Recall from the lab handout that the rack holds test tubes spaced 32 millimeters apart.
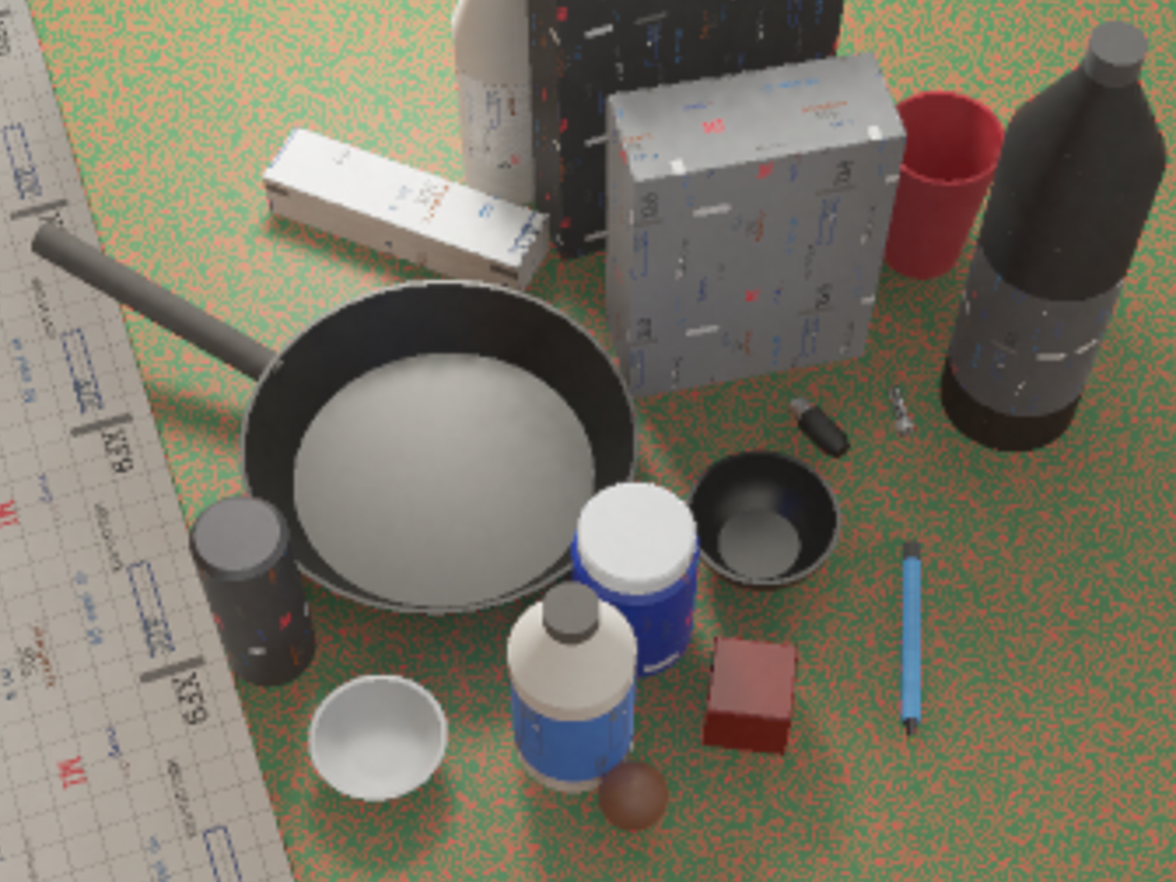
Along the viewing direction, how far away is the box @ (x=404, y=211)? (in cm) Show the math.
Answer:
Physical span ≈ 5.7 cm
Edge pixels: (391, 255), (420, 172)
Span in the image = √((420 - 391)² + (255 - 172)²) = 88 px
Focal length ≈ 2020 px
Distance from the camera = focal length · physical span / span in the image = 2020 · 5.7 / 88 = 130.8 cm
